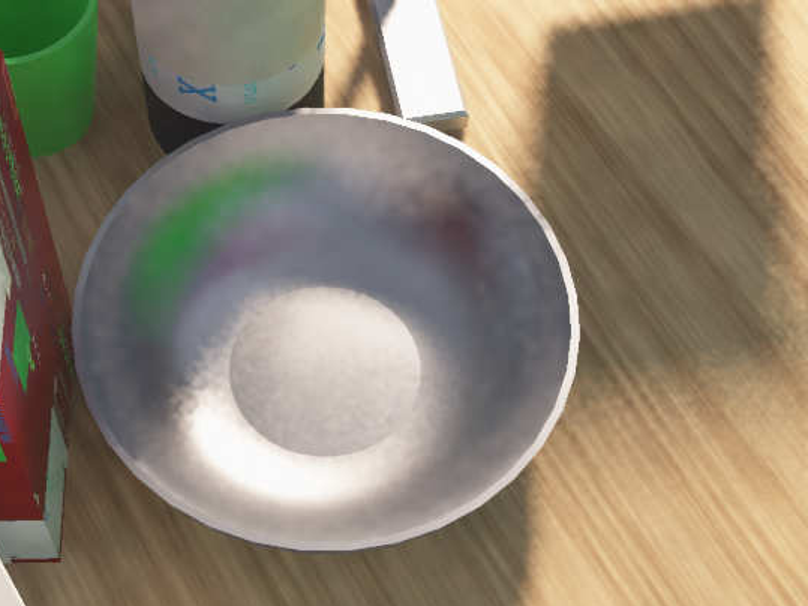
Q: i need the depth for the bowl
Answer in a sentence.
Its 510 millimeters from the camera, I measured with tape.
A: It's 510 millimeters away.
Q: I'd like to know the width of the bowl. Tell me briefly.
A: 149 millimeters wide.
